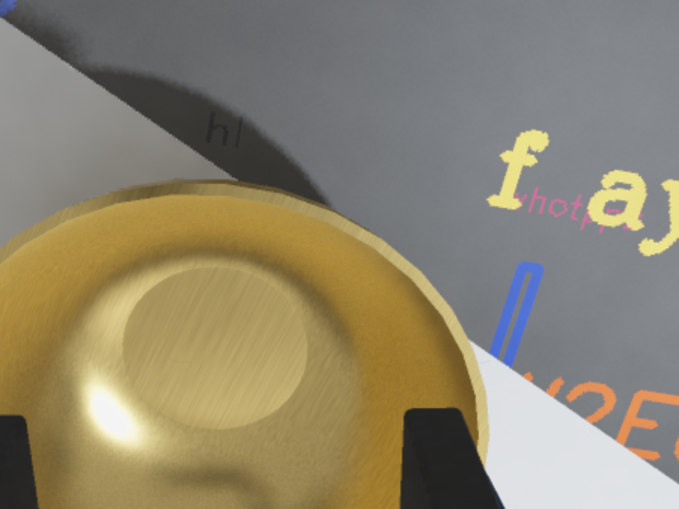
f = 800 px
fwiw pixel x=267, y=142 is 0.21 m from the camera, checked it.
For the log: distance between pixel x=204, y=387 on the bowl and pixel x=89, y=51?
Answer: 0.101 m
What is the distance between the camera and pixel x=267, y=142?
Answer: 0.21 m
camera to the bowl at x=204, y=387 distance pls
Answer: 0.233 m
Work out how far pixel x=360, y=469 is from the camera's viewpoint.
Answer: 0.23 m
